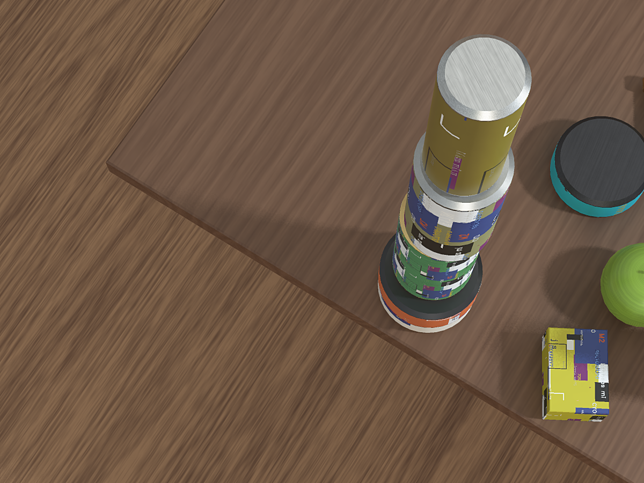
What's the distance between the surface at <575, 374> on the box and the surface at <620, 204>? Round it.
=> 0.16 m
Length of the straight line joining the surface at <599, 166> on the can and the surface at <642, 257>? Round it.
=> 0.1 m
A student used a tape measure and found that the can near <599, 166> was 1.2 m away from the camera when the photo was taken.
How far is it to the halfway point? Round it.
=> 0.6 m
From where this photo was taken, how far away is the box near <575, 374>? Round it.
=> 1.14 m
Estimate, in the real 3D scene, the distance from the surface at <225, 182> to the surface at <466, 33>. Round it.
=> 0.27 m
